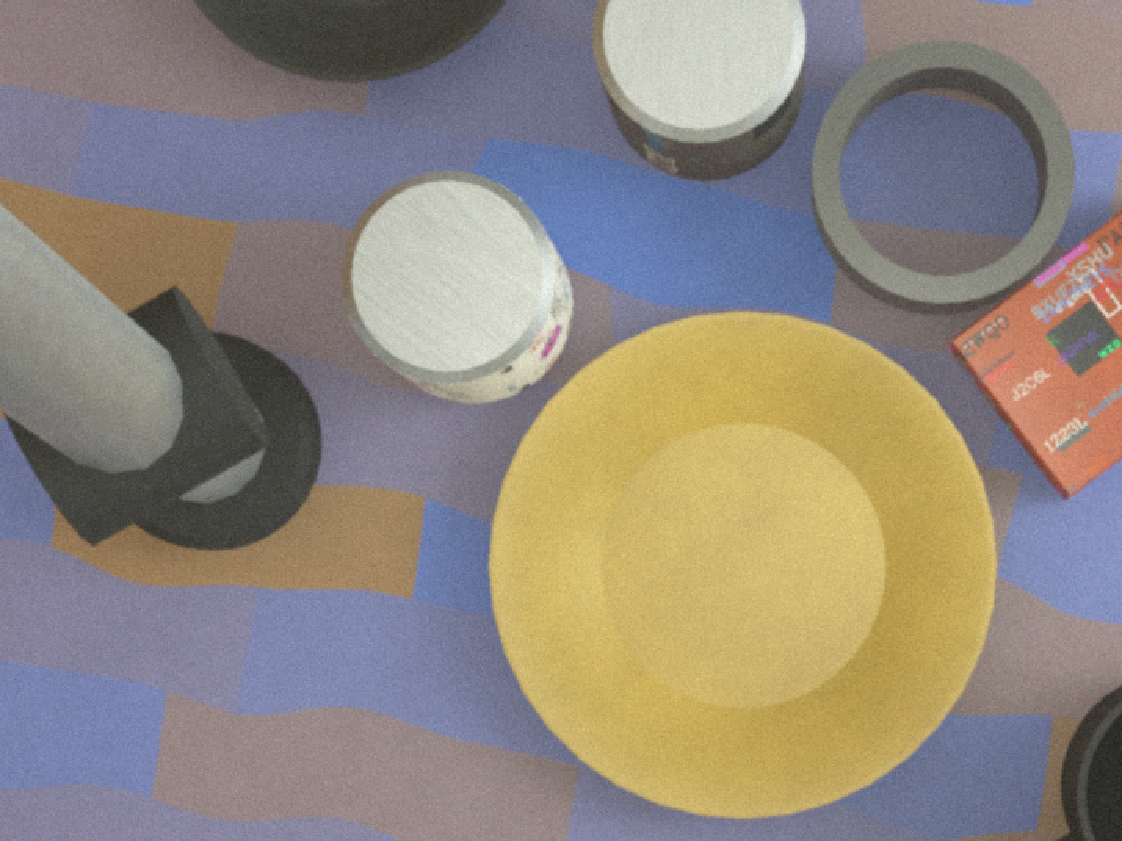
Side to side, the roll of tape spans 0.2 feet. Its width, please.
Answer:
0.2 feet
